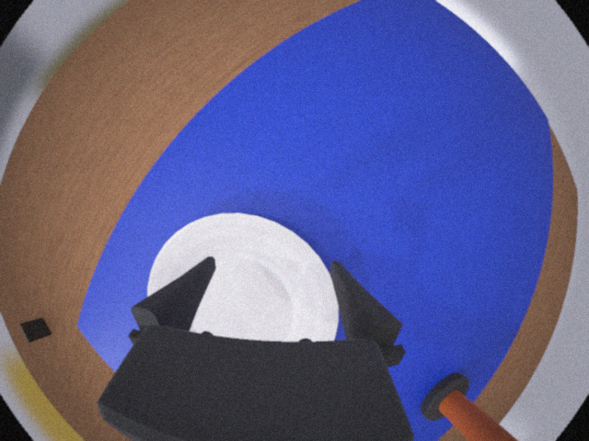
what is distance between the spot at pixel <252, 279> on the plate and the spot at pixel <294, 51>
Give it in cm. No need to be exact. 30 centimetres
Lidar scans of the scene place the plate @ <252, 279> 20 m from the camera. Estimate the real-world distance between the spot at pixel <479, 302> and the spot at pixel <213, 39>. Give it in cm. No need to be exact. 212 centimetres
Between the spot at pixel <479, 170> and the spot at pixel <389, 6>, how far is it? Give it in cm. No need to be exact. 40 centimetres
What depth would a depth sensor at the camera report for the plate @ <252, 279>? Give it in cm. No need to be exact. Roughly 20 centimetres. The 20 m figure must have the wrong number or unit.
